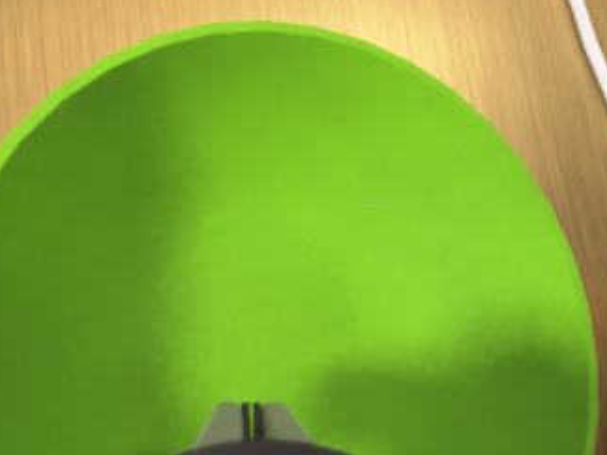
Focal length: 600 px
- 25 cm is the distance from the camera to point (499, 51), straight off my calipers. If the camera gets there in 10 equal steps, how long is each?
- 2.5 cm
